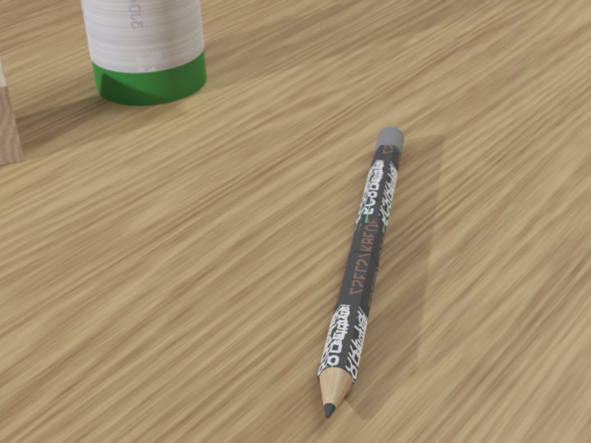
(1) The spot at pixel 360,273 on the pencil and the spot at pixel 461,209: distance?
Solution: about 6 cm
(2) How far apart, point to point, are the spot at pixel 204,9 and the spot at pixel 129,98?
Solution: about 11.4 cm
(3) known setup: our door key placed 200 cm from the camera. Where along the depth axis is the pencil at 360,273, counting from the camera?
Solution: about 26.6 cm
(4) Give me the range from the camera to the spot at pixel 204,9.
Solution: about 48 cm
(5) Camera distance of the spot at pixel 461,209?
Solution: about 31 cm
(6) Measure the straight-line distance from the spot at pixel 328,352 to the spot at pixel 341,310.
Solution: about 1.7 cm
